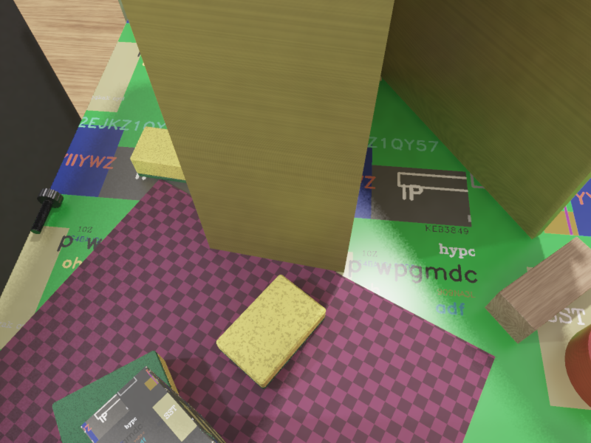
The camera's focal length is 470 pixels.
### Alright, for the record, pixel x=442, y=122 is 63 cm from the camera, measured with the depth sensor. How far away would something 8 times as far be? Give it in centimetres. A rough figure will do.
Going by the figure you gave, it's 504 cm.

